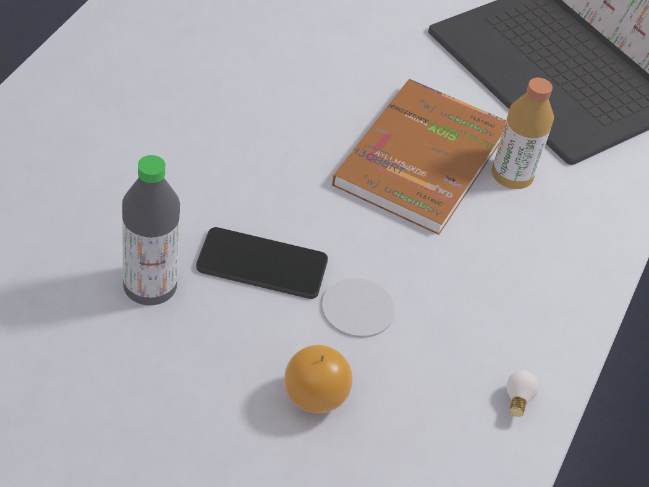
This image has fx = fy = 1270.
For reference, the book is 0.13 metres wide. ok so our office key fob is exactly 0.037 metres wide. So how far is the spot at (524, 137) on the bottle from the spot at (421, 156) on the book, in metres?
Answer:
Approx. 0.12 metres
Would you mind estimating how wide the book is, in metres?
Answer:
0.13 metres
